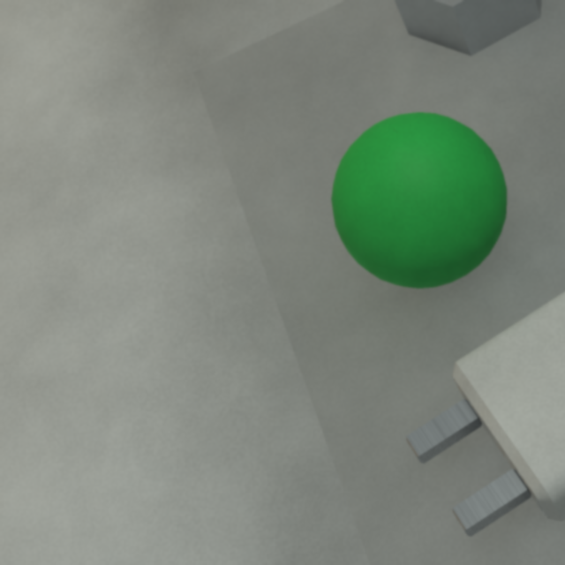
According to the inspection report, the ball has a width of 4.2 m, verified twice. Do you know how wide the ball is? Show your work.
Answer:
4.2 m can't be right, so I'll go by the picture.
Depth ≈ 34.7 cm
Opposite edges: (331, 200), (507, 200)
Span in pixels = 507 − 331 = 176 px
Focal length ≈ 1460 px
Actual span = depth × span in pixels / focal length = 34.7 × 176 / 1460 = 4.2 cm
